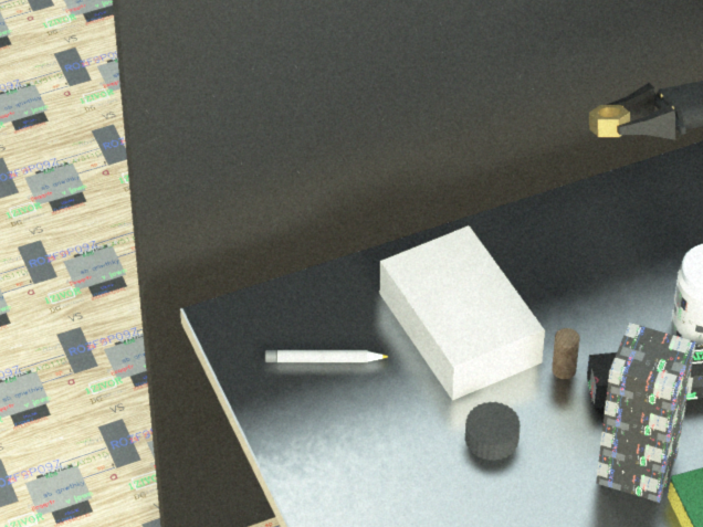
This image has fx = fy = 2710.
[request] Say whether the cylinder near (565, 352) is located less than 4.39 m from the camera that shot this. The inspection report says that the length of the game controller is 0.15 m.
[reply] yes
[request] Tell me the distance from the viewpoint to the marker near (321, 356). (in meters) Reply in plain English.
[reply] Around 3.05 m.
